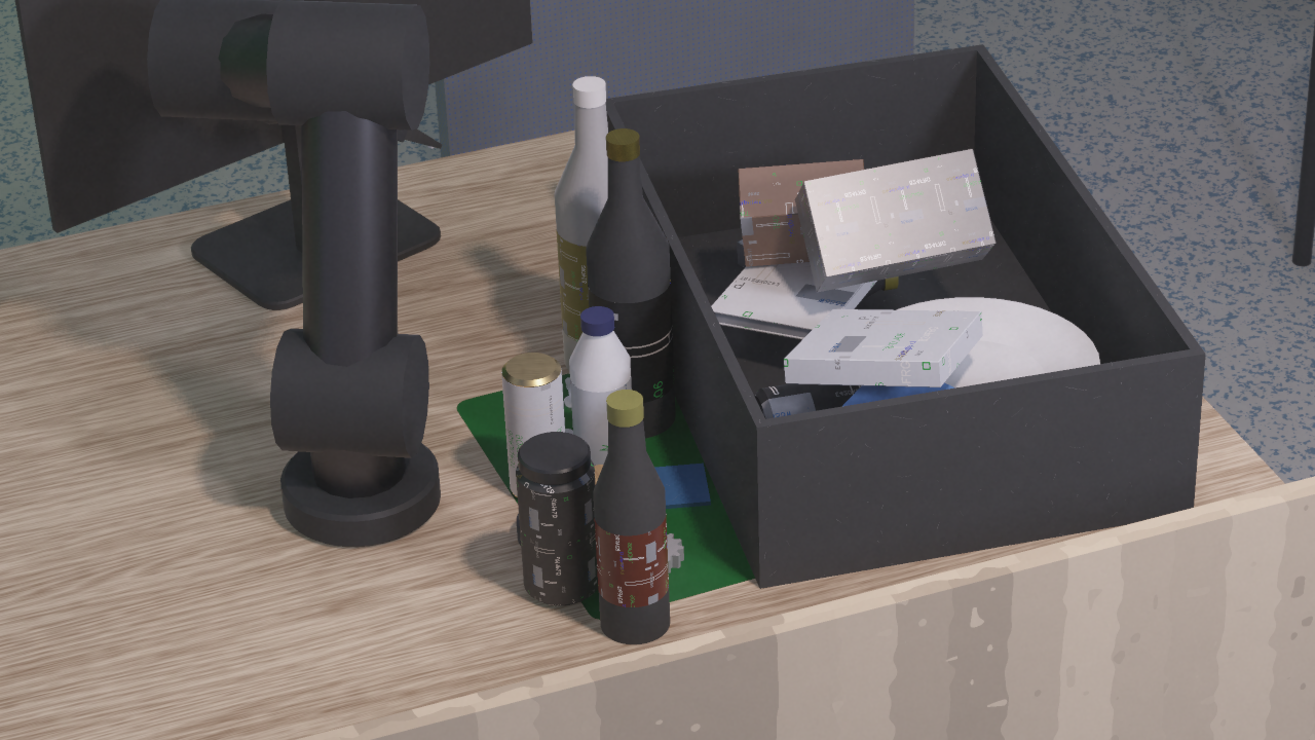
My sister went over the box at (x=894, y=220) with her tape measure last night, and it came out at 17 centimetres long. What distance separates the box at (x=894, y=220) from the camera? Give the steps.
Physical size ≈ 17.0 cm (given)
Edge pixels: (803, 238), (986, 202)
Size in the image = sqrt((986 - 803)^2 + (238 - 202)^2) = 187 px
Focal length ≈ 3070 px
Distance from the camera = focal length * physical size / size in the image = 3070 * 17.0 / 187 = 279.1 cm
